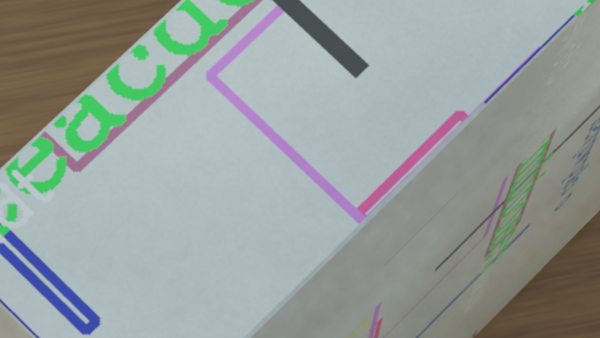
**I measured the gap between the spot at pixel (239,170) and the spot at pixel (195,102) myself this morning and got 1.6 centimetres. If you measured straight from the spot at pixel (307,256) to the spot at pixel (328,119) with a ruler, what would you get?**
I get 2.8 centimetres.

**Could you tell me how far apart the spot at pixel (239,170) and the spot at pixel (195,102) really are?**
It comes to 1.6 centimetres.

